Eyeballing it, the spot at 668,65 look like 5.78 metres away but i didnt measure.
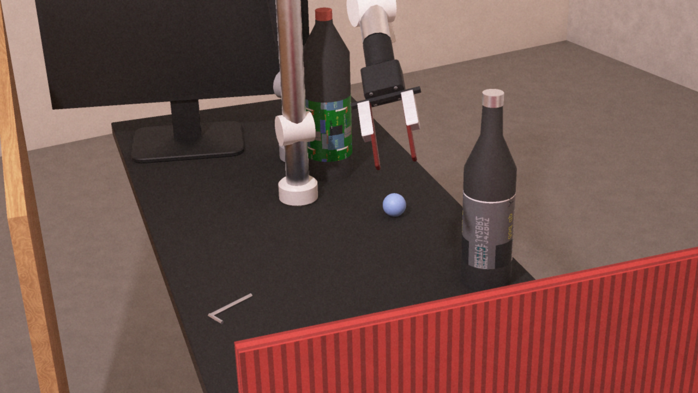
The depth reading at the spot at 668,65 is 5.06 metres.
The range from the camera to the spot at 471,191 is 1.47 metres.
